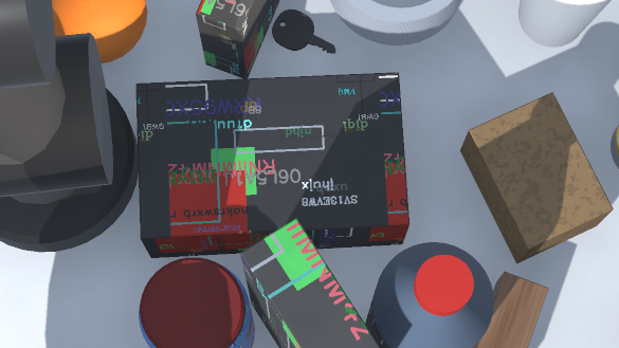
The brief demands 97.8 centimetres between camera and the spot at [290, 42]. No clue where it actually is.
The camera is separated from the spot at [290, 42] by 96.3 centimetres.
